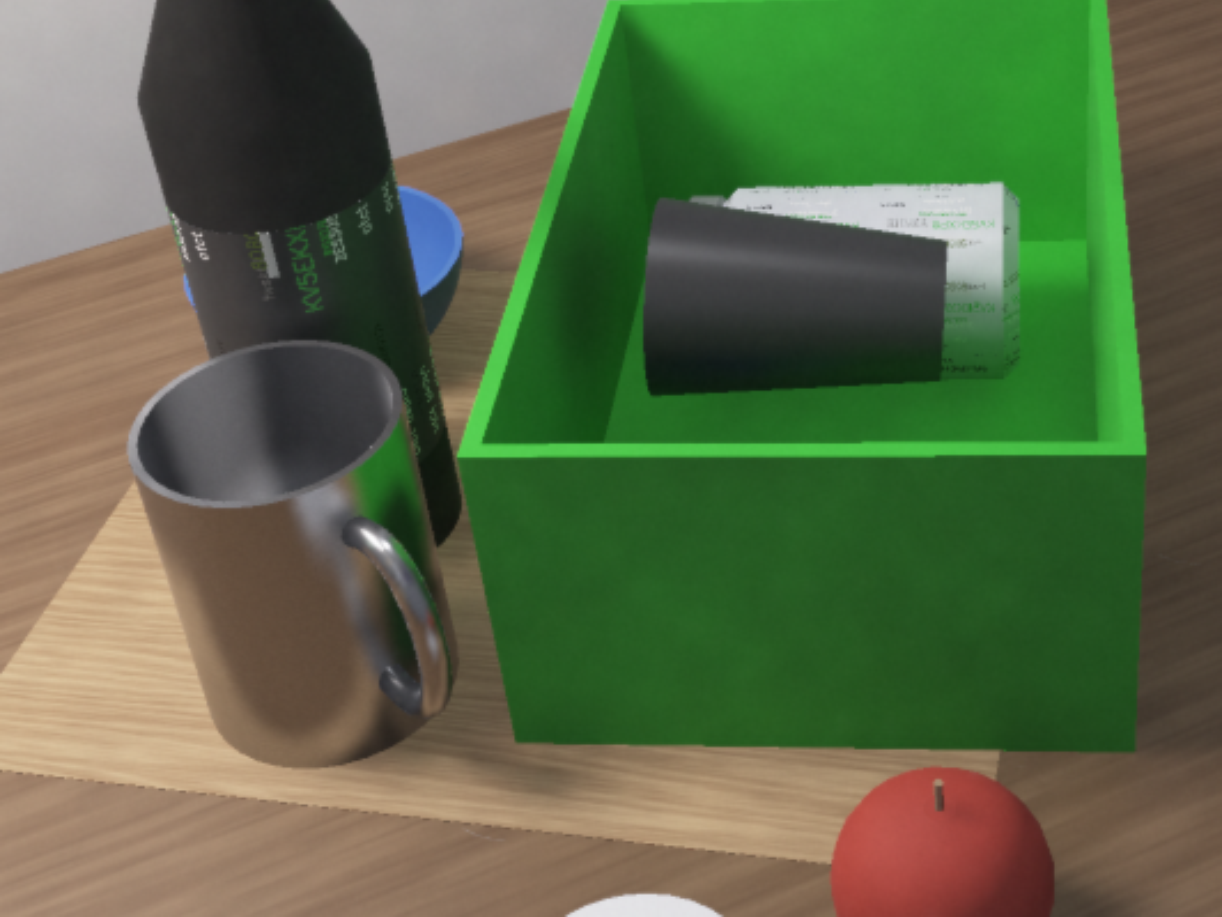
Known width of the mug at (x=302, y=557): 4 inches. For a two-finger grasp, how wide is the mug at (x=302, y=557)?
The width of the mug at (x=302, y=557) is 4 inches.
